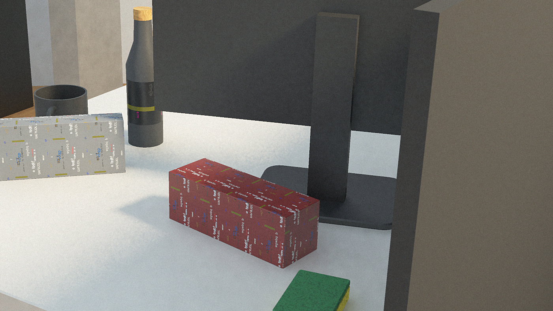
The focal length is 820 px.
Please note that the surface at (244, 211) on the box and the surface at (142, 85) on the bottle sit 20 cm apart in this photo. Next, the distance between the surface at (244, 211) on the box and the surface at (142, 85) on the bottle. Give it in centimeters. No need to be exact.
Straight line: 20 cm.
